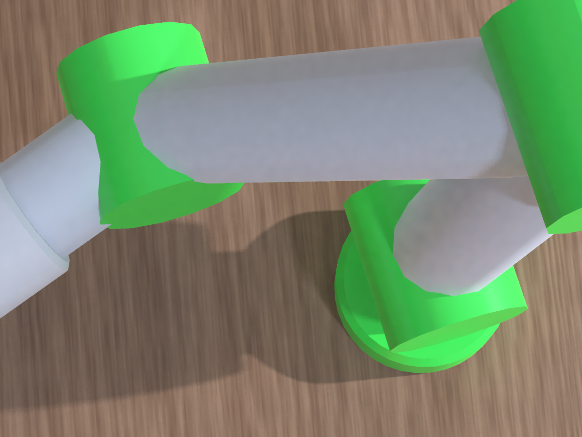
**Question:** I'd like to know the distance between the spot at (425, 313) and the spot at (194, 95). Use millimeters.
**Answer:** 159 mm.

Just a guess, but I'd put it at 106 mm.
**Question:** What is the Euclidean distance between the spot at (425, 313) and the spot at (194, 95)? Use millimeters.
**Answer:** 159 mm.

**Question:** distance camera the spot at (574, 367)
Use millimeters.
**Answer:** 970 mm.

